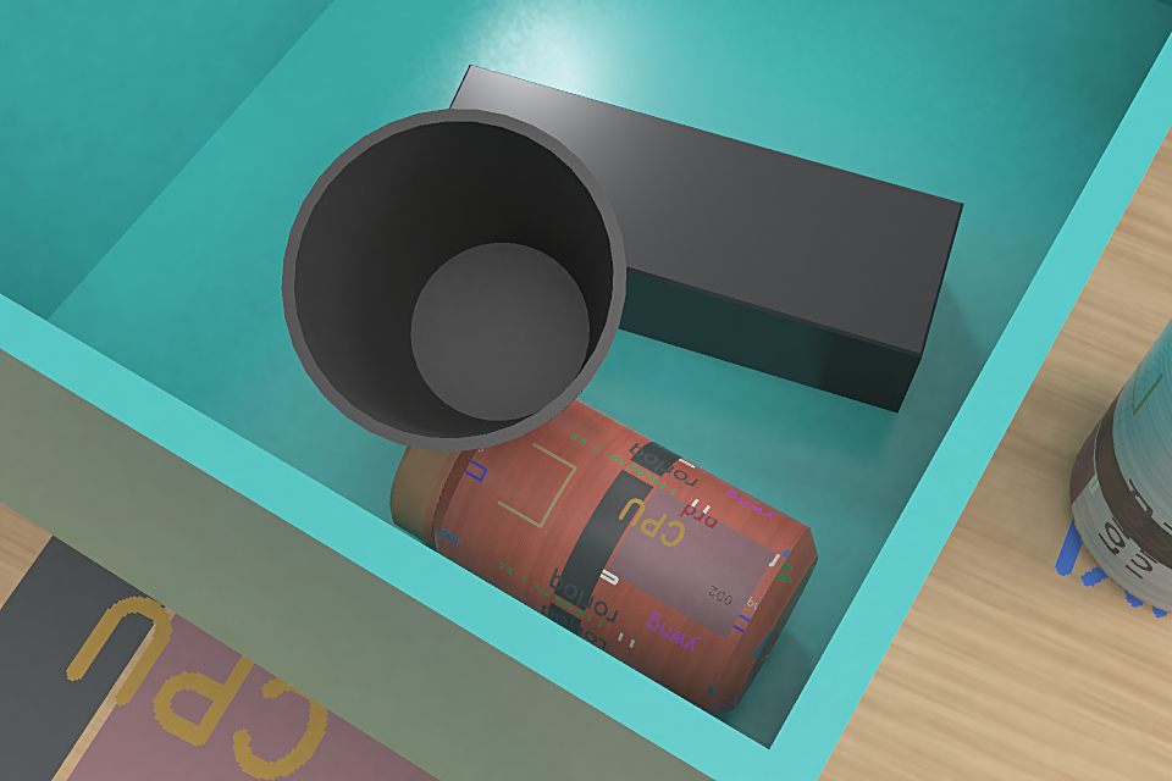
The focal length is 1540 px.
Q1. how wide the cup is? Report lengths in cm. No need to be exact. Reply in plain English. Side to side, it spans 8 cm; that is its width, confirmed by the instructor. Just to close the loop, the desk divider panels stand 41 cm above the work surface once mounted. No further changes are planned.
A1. The physical width of the cup comes out to 8 cm.

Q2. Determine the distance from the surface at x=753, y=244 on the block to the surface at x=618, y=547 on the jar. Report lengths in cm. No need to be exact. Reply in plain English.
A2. Measured in 3D, the distance from the surface at x=753, y=244 on the block to the surface at x=618, y=547 on the jar is 12 cm.

